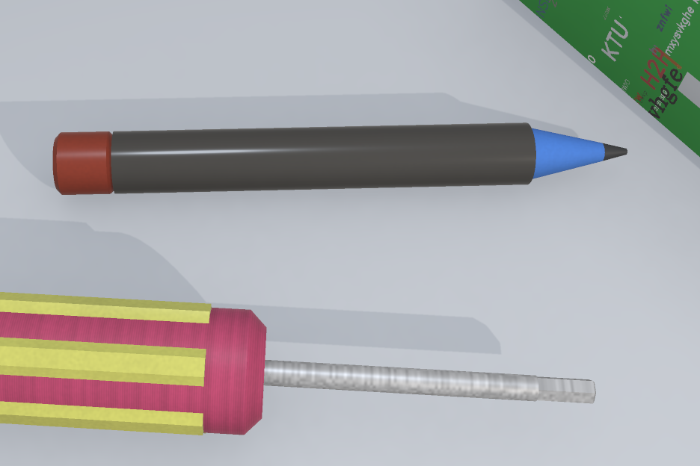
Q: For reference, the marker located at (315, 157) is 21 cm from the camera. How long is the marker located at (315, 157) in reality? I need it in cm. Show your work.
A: Depth ≈ 21.0 cm (from the question)
Edge pixels: (52, 163), (626, 151)
Span in the image = √((626 - 52)² + (163 - 151)²) = 574 px
Focal length ≈ 990 px
Actual span = depth · span in the image / focal length = 21.0 · 574 / 990 = 12.2 cm
